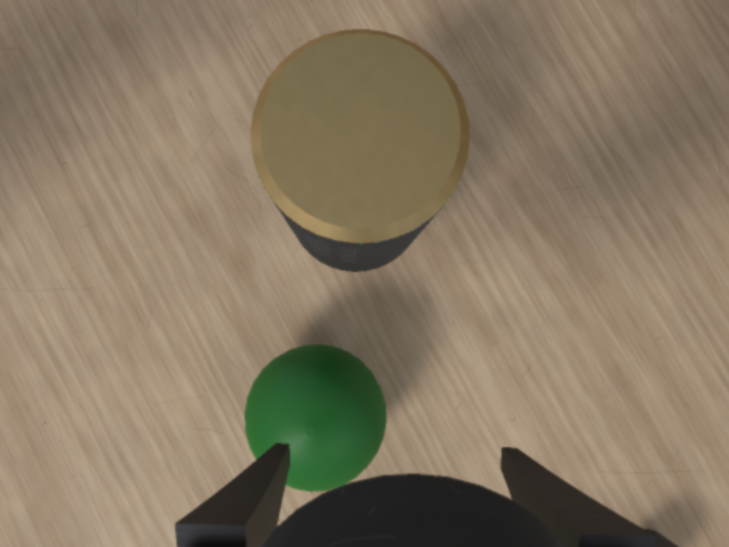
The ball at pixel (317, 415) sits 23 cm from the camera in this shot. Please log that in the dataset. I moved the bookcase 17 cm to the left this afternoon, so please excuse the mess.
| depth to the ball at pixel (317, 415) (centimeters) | 23 |
